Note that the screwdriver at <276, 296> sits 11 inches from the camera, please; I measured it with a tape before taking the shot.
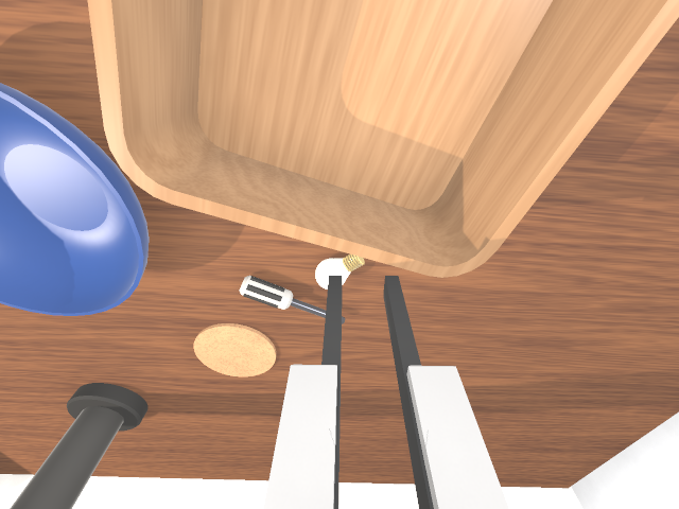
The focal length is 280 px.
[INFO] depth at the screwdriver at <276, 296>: 11 inches
